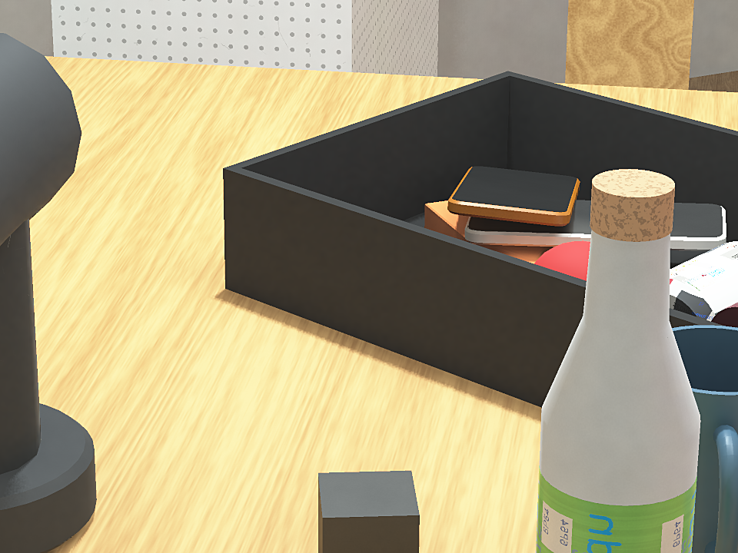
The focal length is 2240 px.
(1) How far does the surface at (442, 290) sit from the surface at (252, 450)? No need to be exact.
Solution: 15 centimeters
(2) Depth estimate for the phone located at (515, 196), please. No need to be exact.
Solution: 131 centimeters
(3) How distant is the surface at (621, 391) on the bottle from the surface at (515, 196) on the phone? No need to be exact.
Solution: 50 centimeters
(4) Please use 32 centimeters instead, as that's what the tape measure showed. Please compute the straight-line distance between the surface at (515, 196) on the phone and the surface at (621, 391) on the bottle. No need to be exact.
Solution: 32 centimeters
